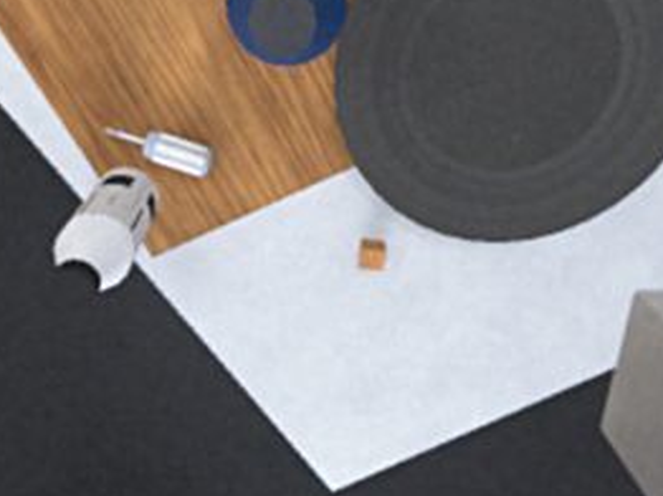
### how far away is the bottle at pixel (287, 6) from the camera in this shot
Roughly 287 millimeters

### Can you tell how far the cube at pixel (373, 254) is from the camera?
Roughly 532 millimeters

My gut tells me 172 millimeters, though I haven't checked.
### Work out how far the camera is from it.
Roughly 532 millimeters

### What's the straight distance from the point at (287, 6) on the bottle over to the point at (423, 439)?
Roughly 480 millimeters

